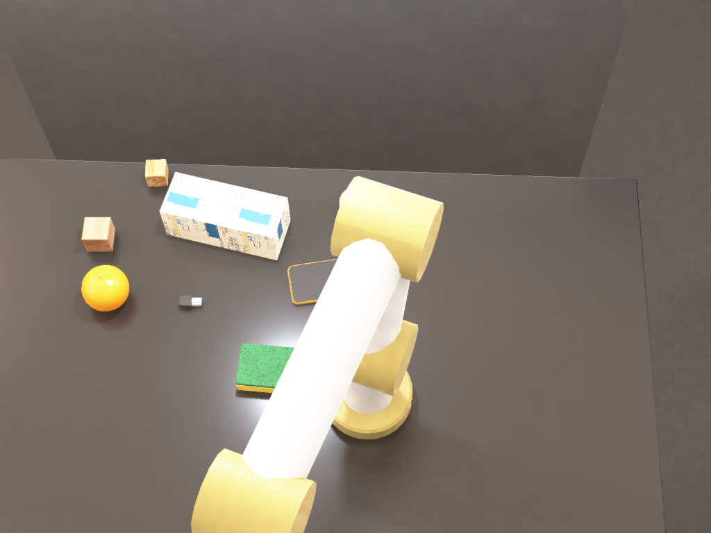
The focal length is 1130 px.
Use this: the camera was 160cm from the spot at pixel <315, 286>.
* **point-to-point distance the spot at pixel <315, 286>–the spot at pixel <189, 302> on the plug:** 18cm
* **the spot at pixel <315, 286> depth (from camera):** 160cm
